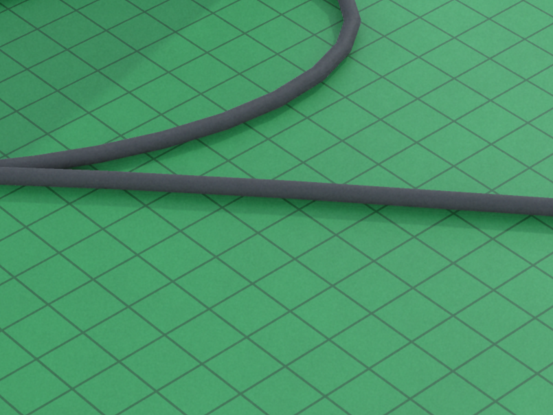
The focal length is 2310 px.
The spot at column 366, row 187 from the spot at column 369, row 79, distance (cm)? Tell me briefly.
About 4.9 cm apart.
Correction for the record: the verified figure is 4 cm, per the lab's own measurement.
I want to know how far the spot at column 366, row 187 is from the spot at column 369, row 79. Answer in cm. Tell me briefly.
I get 4 cm.
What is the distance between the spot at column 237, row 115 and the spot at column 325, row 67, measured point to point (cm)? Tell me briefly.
Straight line: 2.4 cm.
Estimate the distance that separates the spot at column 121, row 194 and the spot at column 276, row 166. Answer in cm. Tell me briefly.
I get 3.1 cm.
